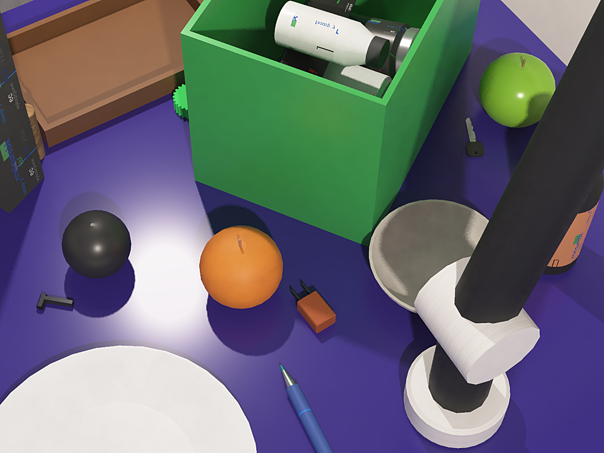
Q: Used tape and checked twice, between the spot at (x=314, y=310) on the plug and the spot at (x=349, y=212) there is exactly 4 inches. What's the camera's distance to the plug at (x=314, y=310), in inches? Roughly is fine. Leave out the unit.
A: 44
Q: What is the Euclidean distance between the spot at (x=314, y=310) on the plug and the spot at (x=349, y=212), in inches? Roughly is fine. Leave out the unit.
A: 4
